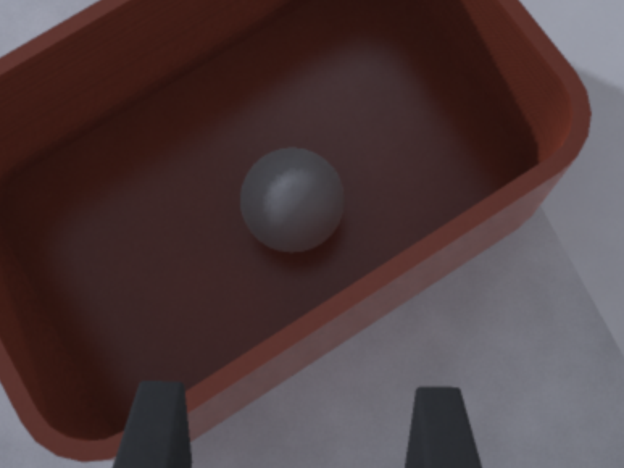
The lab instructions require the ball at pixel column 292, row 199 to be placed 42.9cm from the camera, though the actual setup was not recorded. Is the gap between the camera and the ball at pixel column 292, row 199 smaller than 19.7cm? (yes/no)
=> No
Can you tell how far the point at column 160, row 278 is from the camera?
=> 35.1cm
